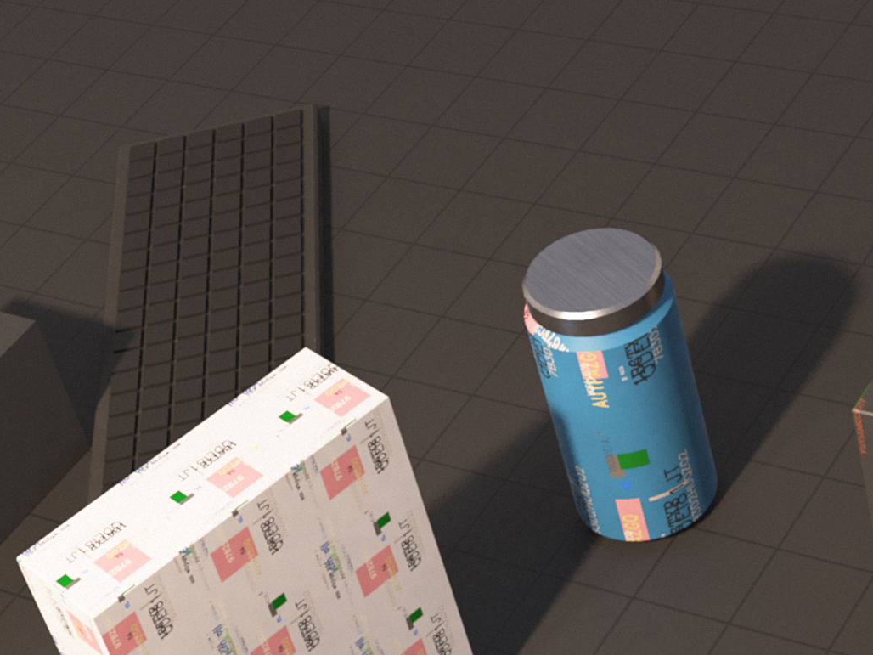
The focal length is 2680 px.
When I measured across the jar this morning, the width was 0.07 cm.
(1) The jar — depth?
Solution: 1.27 m
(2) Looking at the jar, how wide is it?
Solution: It looks closer to 0.07 m, so I'd double-check that 0.07 cm.
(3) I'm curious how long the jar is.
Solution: 0.16 m
